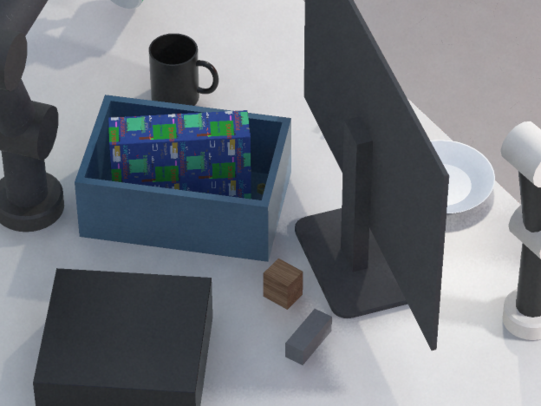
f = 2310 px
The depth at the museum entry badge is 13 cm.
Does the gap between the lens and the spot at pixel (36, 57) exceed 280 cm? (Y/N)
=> Y.
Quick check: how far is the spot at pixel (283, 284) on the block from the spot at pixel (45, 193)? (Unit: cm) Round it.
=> Around 42 cm.
